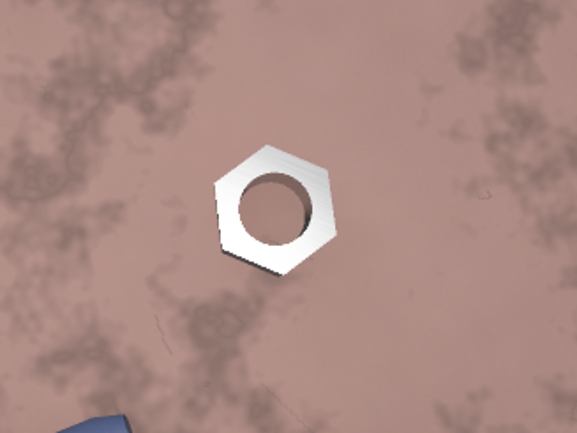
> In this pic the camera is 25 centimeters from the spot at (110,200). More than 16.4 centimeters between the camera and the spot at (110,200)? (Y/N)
Y.
